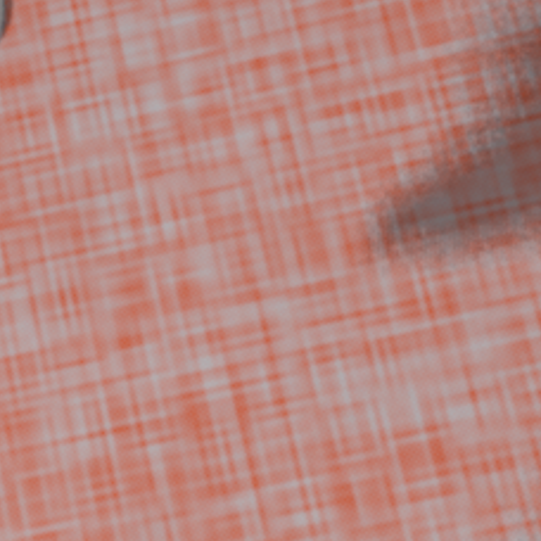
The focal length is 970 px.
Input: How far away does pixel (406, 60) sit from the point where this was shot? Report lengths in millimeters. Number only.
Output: 172
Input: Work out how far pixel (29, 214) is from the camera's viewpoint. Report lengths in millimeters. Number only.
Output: 163
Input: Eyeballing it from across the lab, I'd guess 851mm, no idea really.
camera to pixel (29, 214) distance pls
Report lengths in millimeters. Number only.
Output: 163
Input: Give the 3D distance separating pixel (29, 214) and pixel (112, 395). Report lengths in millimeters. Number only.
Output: 34
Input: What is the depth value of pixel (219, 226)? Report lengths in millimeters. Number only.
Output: 164
